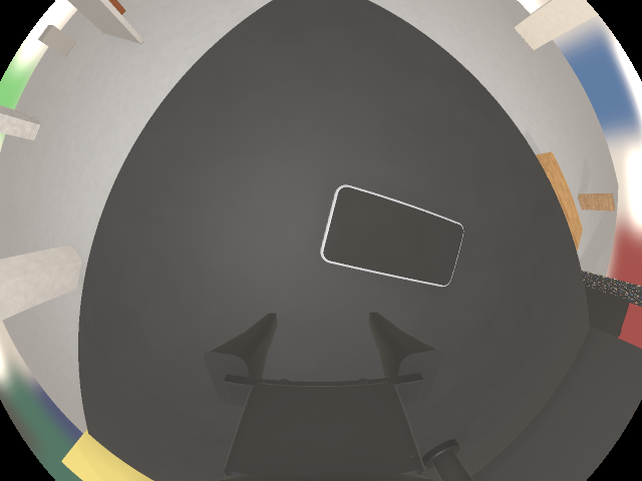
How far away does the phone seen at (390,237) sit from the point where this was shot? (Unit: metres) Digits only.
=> 0.197
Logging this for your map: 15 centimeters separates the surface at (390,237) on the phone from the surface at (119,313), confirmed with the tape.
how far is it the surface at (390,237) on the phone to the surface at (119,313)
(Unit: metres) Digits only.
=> 0.15
